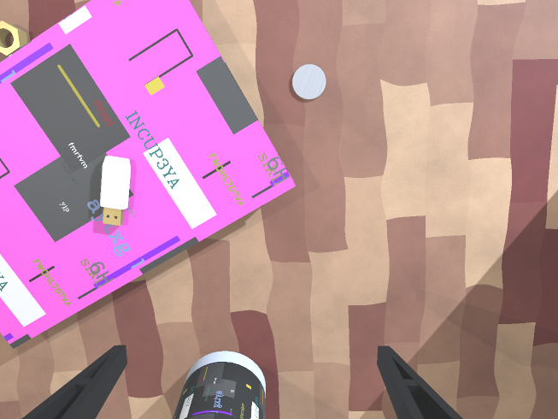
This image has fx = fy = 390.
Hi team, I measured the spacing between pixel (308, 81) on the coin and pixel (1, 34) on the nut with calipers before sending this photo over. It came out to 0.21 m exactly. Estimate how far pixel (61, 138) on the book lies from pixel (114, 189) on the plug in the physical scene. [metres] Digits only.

0.049

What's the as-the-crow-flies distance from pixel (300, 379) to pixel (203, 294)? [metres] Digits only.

0.108

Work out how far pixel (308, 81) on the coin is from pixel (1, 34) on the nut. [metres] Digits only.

0.21

